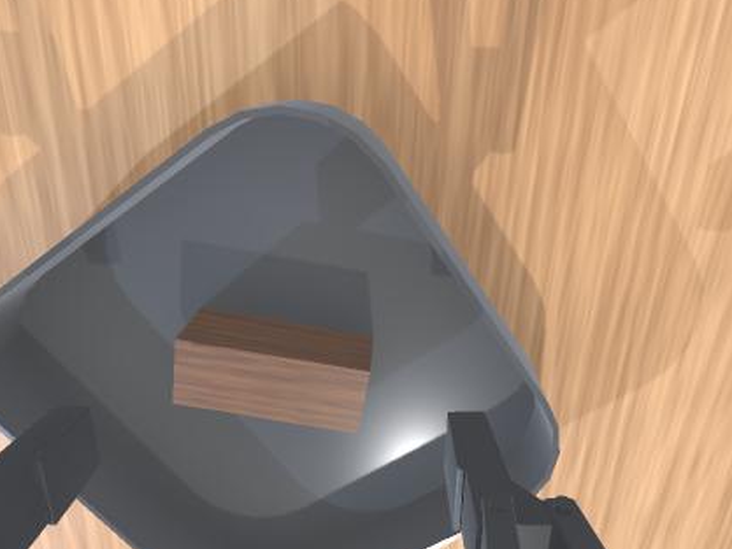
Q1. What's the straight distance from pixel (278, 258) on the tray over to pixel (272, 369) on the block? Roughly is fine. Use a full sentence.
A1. The segment joining pixel (278, 258) on the tray and pixel (272, 369) on the block has a length of 4 cm.

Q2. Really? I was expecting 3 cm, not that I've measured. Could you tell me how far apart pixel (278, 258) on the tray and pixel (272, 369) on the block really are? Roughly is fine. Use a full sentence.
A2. As the crow flies, pixel (278, 258) on the tray to pixel (272, 369) on the block is 4 cm.

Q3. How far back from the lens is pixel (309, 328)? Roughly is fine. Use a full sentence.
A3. The z-distance from the camera to pixel (309, 328) is 20 cm.

